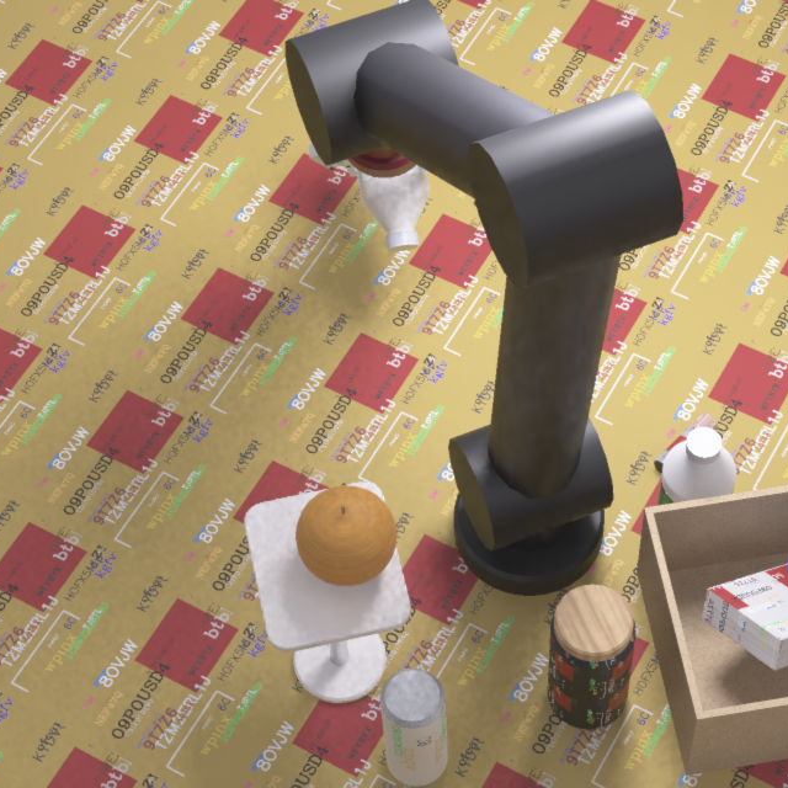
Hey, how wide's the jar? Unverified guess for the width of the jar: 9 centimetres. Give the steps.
Depth ≈ 177.2 cm
Edge pixels: (549, 654), (632, 659)
Size in pixels = √((632 − 549)² + (659 − 654)²) = 83 px
Focal length ≈ 2140 px
Real size = depth × size in pixels / focal length = 177.2 × 83 / 2140 = 6.9 cm
